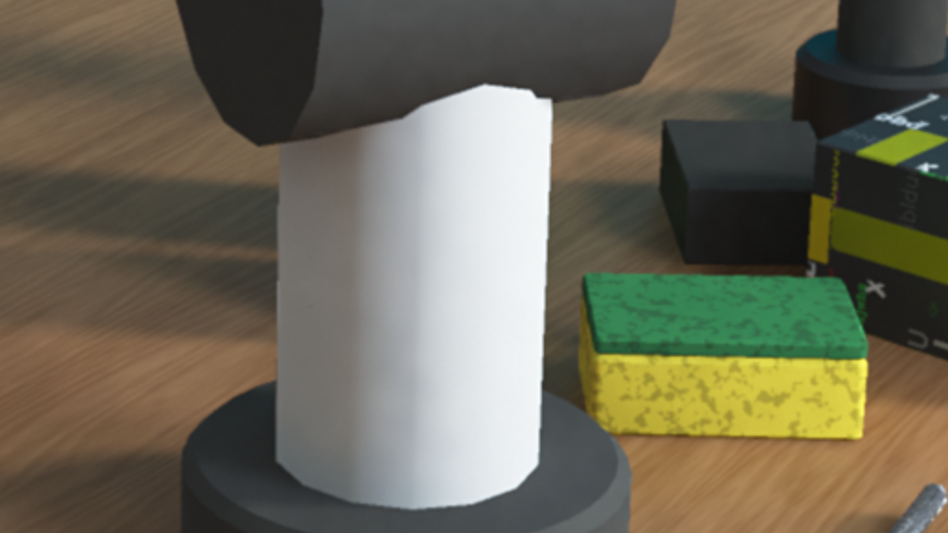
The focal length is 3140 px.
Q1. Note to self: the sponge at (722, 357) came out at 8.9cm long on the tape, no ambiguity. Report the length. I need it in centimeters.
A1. 8.9cm.

